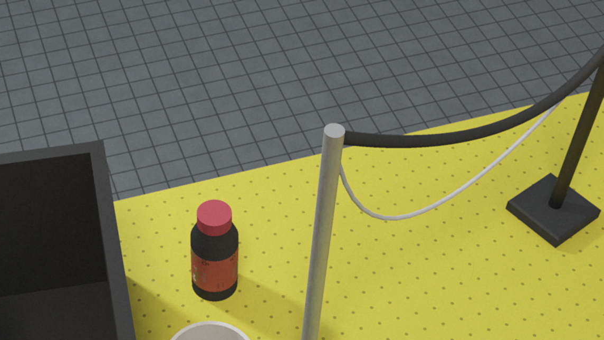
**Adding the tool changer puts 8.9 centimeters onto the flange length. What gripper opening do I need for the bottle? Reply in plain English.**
Looks like 4.1 centimeters.

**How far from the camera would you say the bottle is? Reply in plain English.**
Approximately 85.3 centimeters.

